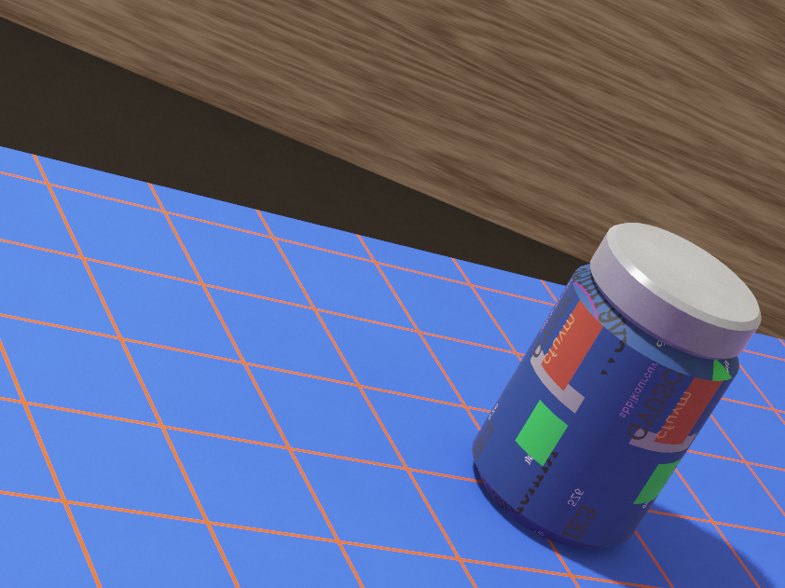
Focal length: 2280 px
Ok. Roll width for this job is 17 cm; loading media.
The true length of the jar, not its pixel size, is 10.7 cm.
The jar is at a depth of 71 cm.
